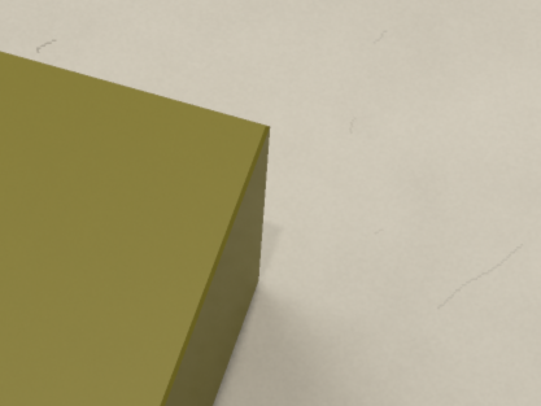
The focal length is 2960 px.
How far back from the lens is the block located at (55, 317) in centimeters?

41.6 centimetres.

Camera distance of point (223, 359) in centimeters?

45.8 centimetres.

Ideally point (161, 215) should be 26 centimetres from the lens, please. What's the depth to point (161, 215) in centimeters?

42.6 centimetres.

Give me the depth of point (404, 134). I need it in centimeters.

49 centimetres.

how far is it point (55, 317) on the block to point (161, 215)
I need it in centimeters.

2.3 centimetres.

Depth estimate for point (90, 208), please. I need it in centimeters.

42.7 centimetres.

